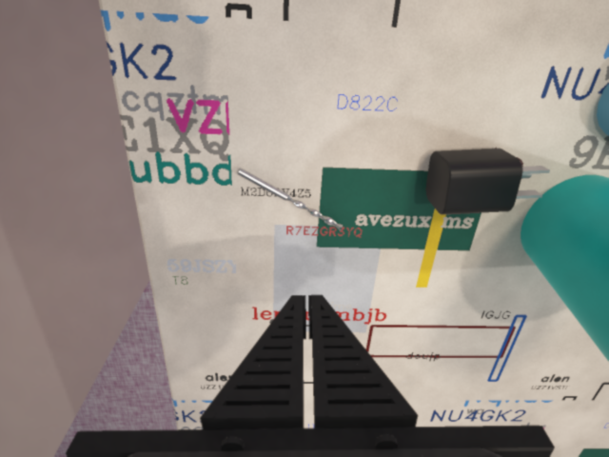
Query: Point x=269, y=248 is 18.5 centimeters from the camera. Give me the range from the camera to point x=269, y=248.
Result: From what you told me, 18.5 centimeters.
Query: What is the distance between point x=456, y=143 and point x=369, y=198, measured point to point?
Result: It comes to 4.4 centimeters.
